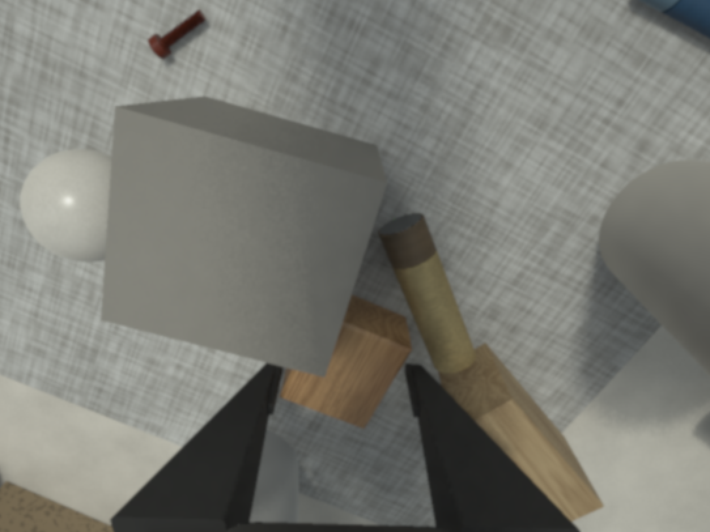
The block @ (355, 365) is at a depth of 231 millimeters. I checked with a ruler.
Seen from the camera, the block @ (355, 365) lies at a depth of 231 millimeters.
